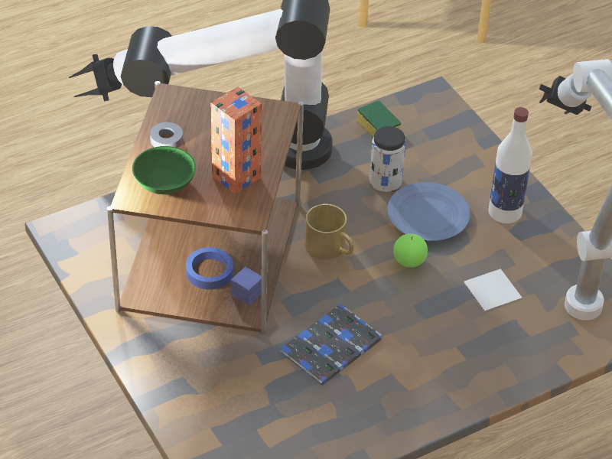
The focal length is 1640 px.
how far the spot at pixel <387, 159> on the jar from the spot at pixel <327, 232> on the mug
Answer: 0.8 ft
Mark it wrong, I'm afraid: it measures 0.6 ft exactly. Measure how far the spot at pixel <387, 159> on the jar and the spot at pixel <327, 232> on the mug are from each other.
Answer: 0.6 ft
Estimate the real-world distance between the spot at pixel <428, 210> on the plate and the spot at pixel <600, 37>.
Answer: 4.2 ft
